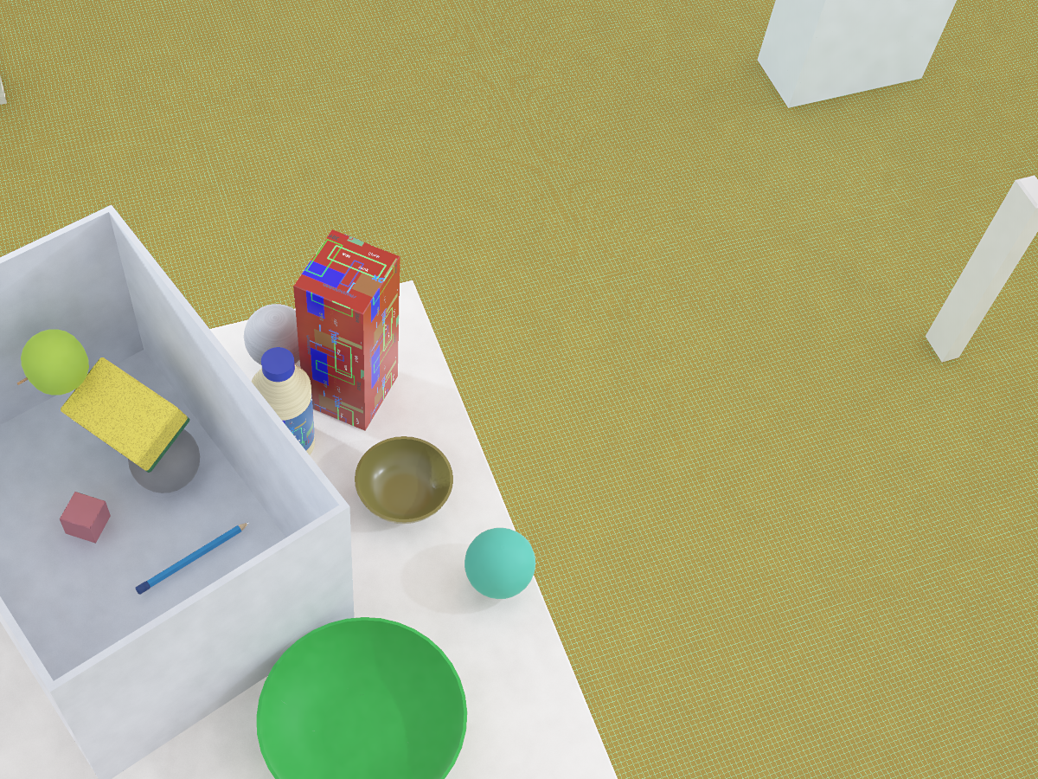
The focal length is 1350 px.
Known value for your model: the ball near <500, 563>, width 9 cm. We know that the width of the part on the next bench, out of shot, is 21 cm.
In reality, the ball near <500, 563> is 9 cm wide.
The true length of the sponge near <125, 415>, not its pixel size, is 14 cm.
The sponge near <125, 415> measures 9 cm across.
